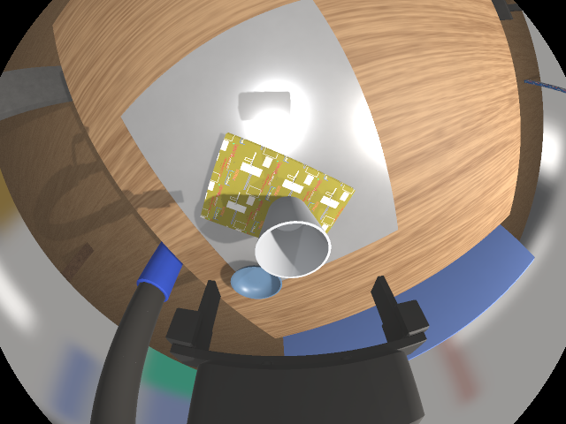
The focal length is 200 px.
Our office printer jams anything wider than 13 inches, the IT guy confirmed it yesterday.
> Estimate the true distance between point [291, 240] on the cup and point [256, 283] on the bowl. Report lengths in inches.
~5.9 inches
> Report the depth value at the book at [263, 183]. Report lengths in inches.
~10.4 inches
